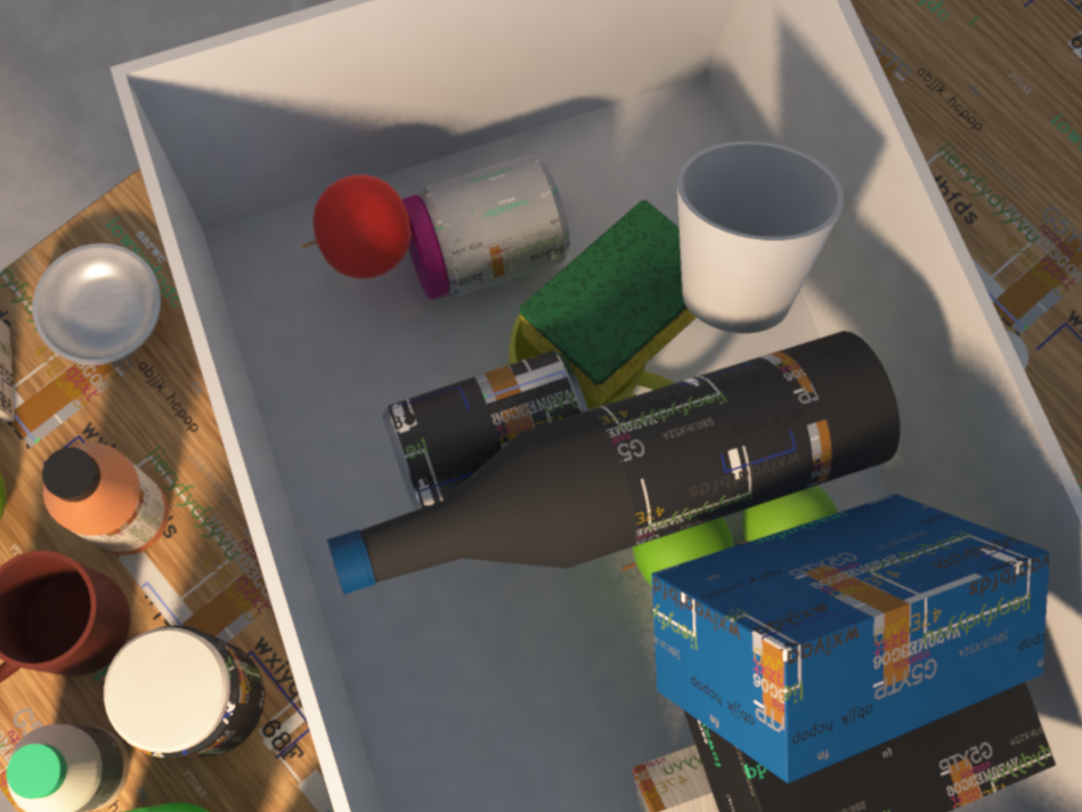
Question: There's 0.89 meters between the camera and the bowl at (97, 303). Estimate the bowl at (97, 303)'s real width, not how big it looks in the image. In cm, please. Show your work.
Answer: Distance = 89.0 cm (from the question)
Edge pixels: (33, 303), (160, 303)
Size in pixels = 160 - 33 = 127 px
Focal length ≈ 1260 px
Actual size = distance · size in pixels / focal length = 89.0 · 127 / 1260 = 9.0 cm
